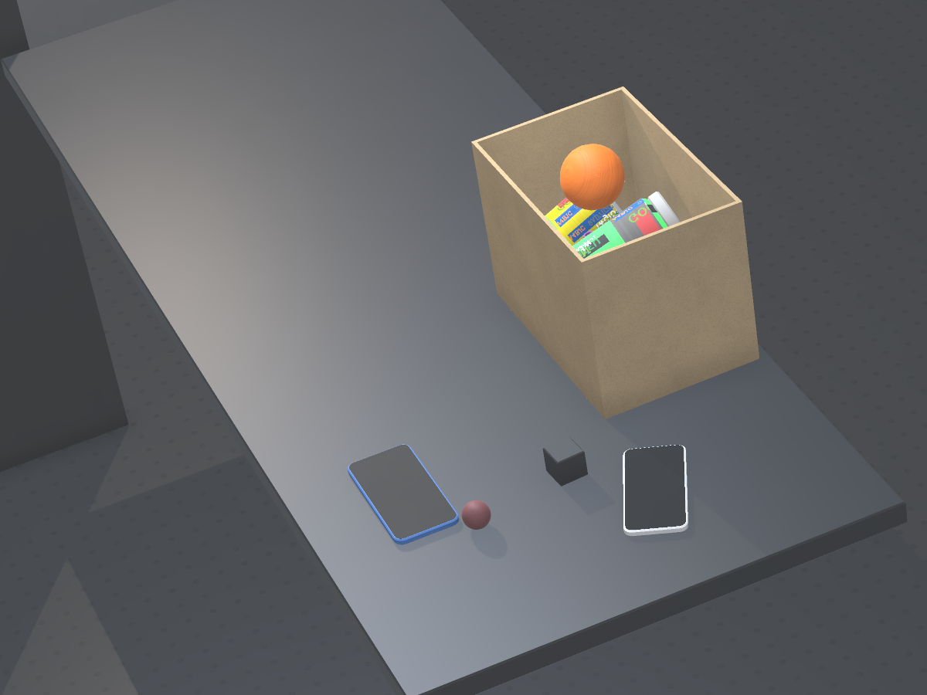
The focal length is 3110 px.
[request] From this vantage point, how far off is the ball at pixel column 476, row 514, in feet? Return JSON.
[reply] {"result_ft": 11.2}
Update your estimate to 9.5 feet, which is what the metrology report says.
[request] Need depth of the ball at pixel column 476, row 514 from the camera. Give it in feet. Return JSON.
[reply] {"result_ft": 9.5}
